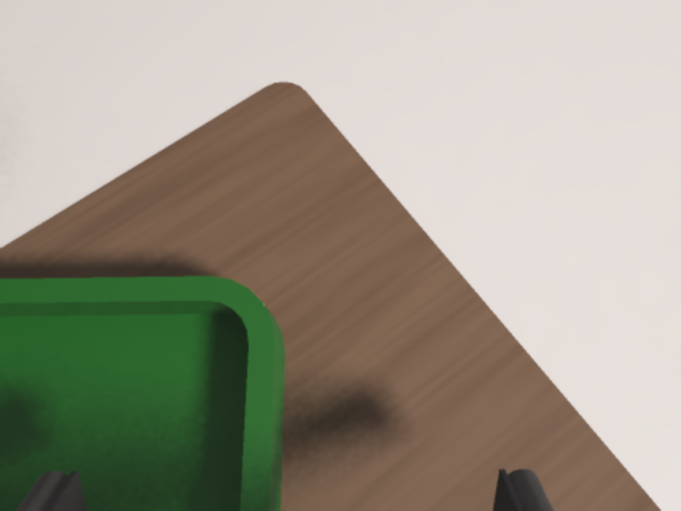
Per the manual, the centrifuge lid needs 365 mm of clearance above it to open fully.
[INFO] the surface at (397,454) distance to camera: 157 mm
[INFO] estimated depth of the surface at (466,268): 176 mm
